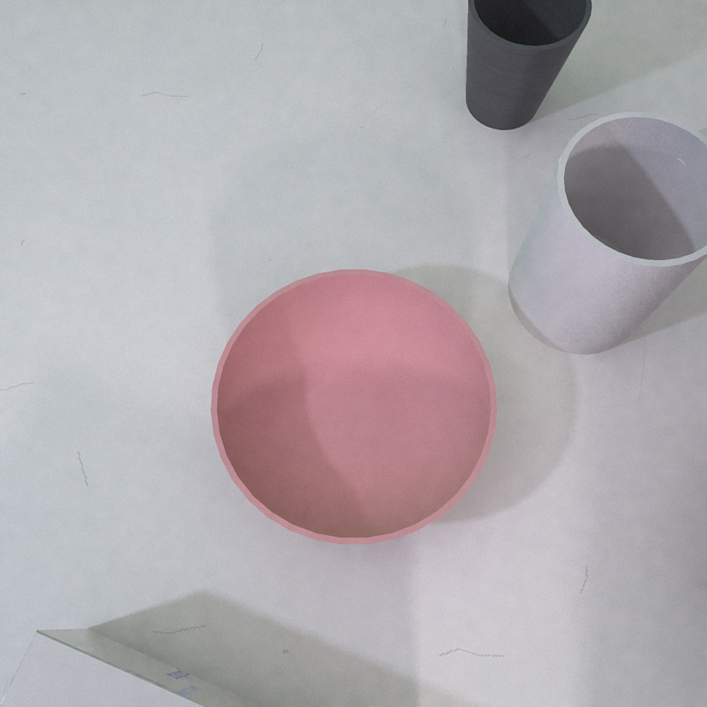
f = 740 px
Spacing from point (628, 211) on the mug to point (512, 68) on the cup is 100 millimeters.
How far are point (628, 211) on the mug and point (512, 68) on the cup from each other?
100 millimeters
